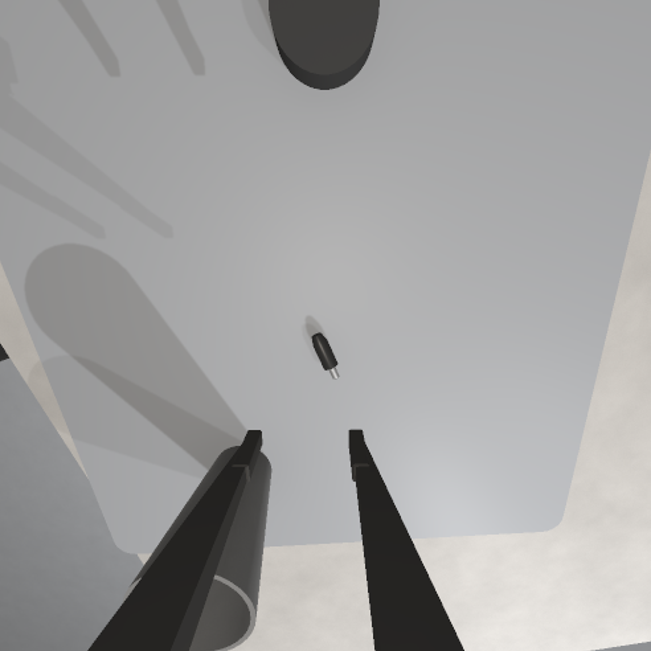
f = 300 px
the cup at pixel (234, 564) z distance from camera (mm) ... 154
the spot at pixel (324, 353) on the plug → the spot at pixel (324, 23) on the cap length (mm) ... 185
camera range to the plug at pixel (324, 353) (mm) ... 216
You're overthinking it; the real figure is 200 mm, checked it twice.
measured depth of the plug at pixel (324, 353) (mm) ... 200
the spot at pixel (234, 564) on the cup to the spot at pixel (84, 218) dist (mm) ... 218
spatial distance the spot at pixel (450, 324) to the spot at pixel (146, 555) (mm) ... 340
